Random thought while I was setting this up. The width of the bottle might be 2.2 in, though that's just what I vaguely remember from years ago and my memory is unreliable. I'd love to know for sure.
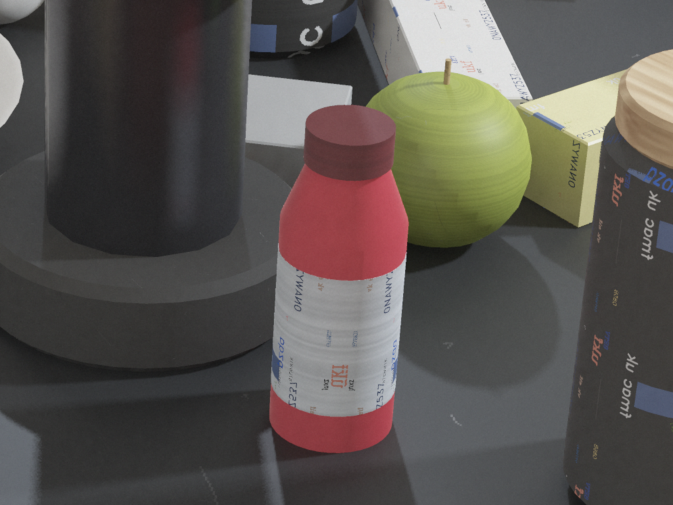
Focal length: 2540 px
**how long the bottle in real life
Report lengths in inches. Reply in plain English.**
The longest visible dimension of the bottle is 4.8 in.

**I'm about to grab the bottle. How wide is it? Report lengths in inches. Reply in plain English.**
The bottle measures 1.7 in across.

